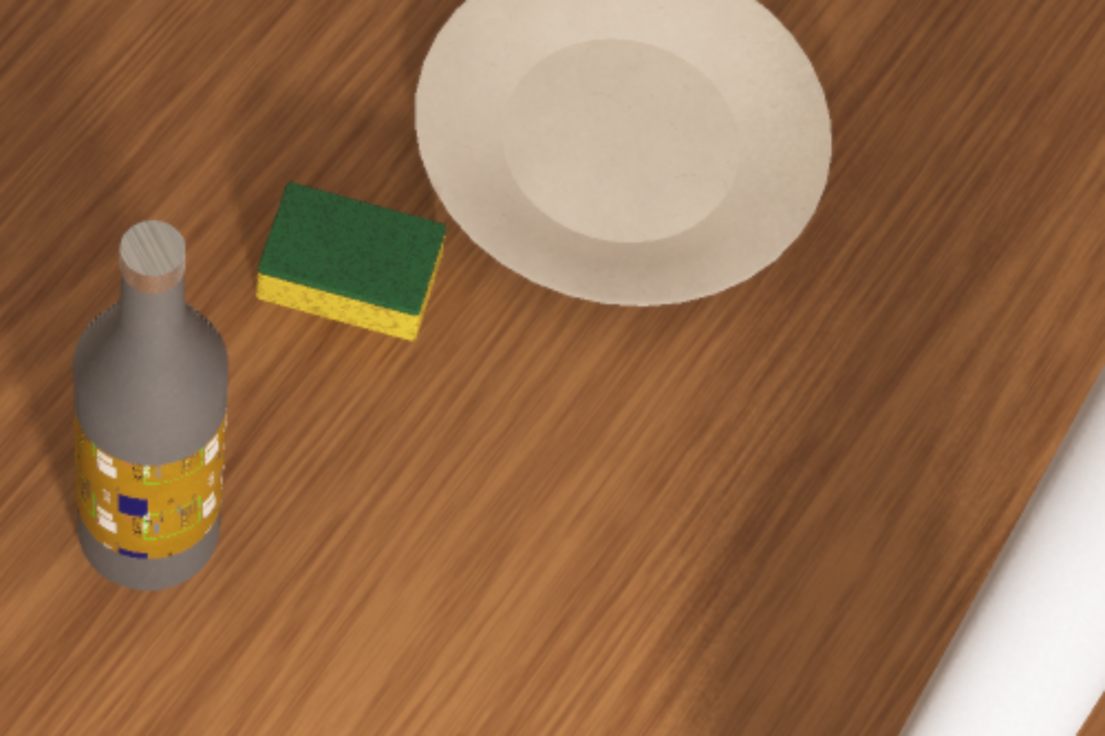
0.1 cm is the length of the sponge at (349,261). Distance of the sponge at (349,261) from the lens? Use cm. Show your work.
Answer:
0.1 cm can't be right, so I'll go by the picture.
Real span ≈ 9.6 cm
Endpoints: (268, 238), (434, 283)
Span in the image = sqrt((434 - 268)^2 + (283 - 238)^2) = 172 px
Focal length ≈ 3510 px
Depth = focal length * real span / span in the image = 3510 * 9.6 / 172 = 195.9 cm
